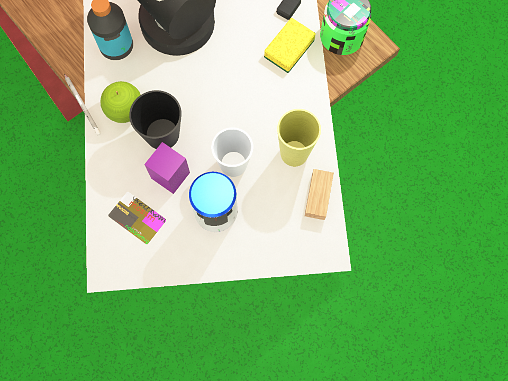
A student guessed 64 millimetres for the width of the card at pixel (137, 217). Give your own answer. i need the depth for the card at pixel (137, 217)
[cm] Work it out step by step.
True span ≈ 5.3 cm
Endpoints: (127, 230), (146, 205)
Span in the image = √((146 - 127)² + (230 - 205)²) = 31 px
Focal length ≈ 650 px
Distance = focal length × true span / span in the image = 650 × 5.3 / 31 = 111.1 cm
